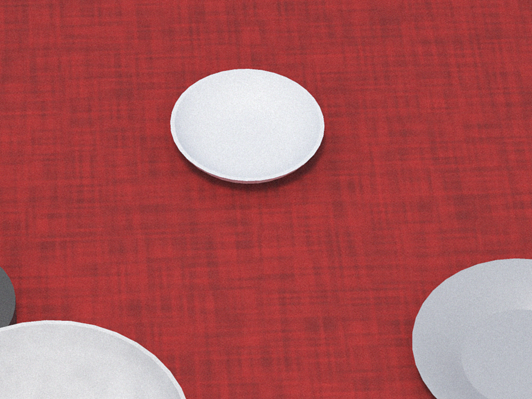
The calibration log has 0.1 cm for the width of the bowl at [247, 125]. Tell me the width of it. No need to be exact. About 0.1 m, going by the photo. Is 0.1 cm a typo?
